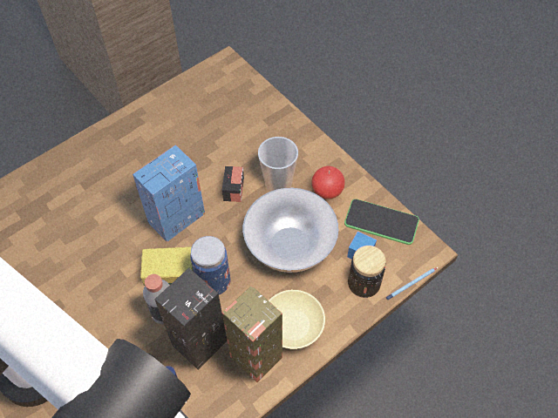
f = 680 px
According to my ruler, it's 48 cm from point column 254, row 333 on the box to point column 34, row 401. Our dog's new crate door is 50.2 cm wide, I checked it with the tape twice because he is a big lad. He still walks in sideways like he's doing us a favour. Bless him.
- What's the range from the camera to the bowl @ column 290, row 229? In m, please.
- Roughly 1.564 m
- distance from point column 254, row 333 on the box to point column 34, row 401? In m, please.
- 0.48 m
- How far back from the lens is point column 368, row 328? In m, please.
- Roughly 1.442 m
